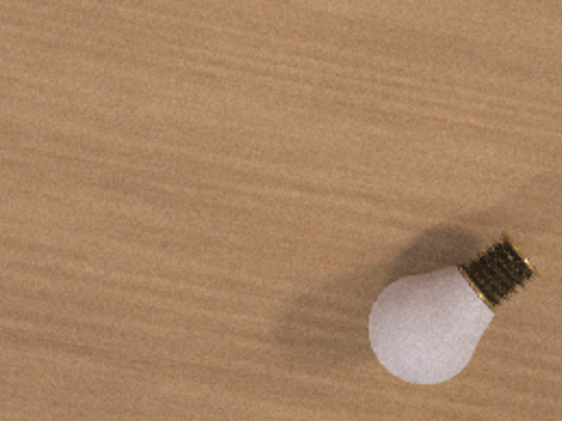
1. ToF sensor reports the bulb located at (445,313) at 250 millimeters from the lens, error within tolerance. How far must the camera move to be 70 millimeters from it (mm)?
180
